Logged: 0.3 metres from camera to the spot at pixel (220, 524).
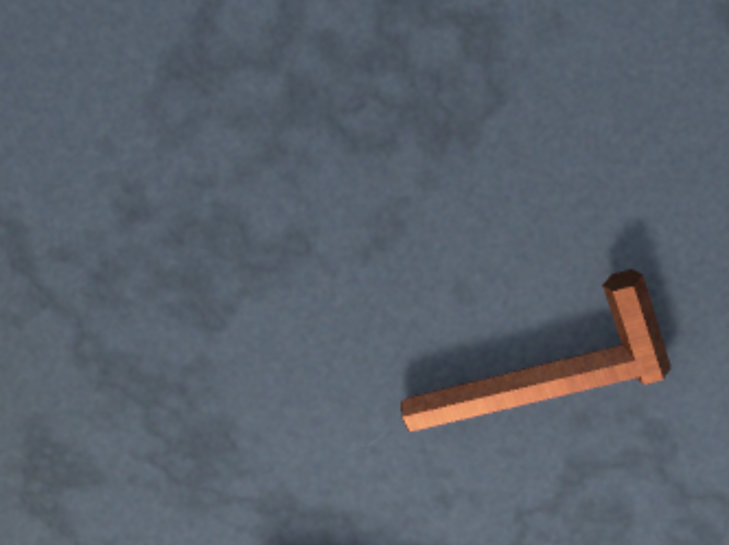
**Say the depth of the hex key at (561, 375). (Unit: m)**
0.239 metres

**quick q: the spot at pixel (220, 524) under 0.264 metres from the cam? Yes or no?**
no

